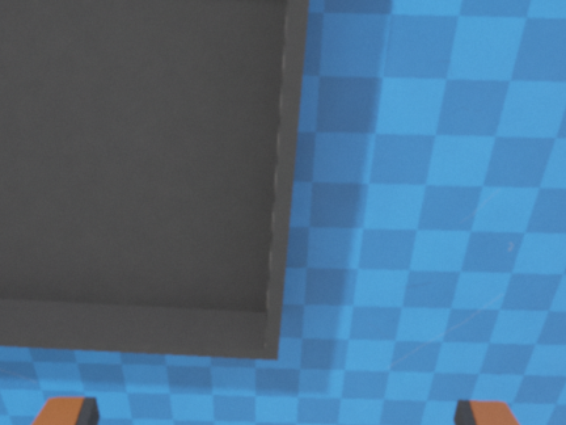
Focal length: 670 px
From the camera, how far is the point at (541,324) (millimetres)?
307mm
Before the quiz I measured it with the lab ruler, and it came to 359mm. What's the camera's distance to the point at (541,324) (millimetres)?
359mm
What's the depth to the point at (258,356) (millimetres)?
332mm
